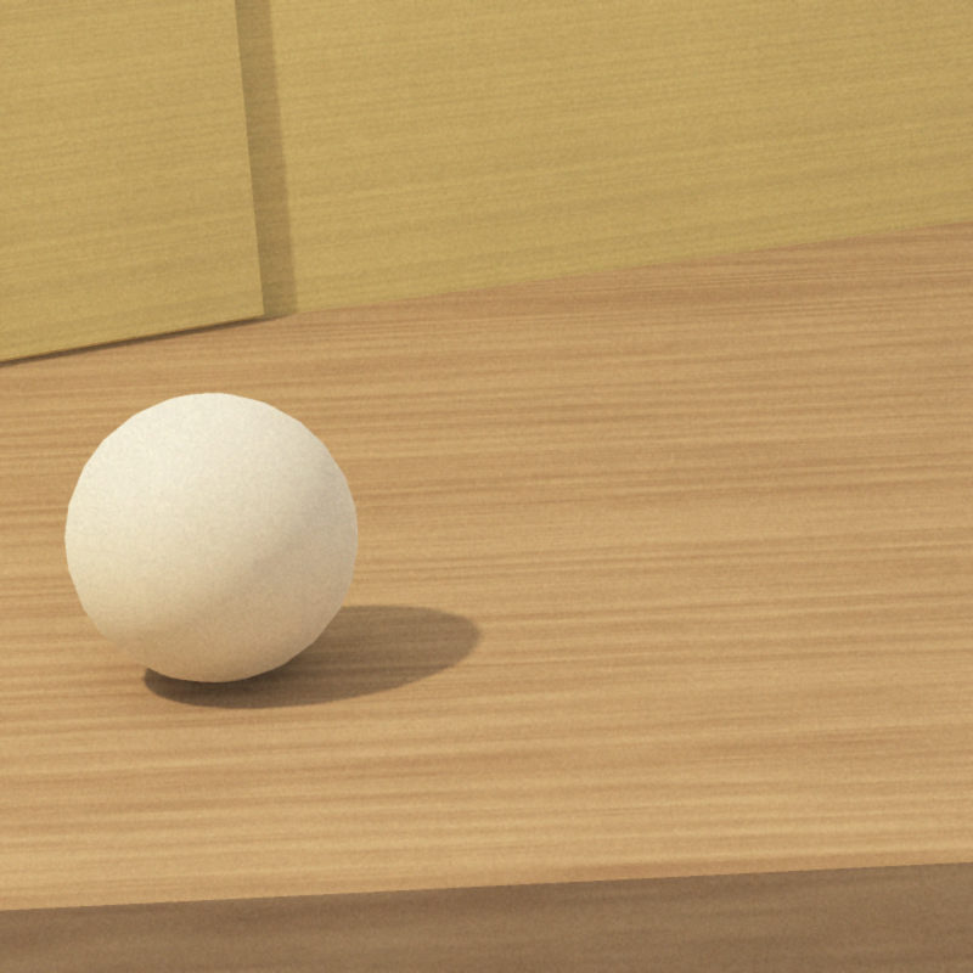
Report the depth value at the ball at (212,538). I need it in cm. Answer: 69.8 centimetres
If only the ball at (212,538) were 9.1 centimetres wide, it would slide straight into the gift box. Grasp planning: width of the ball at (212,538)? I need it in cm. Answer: 6.5 centimetres
